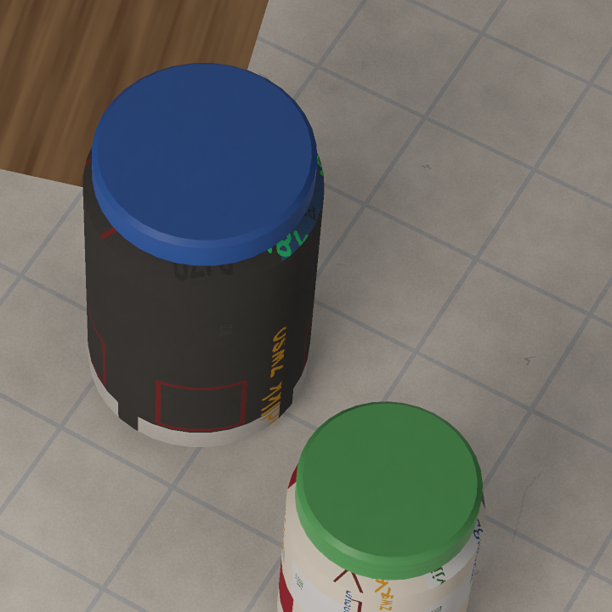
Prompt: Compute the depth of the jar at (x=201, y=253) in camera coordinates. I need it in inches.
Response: 38.9

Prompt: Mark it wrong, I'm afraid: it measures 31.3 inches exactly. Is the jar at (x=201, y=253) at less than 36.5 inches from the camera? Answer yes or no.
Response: Yes.

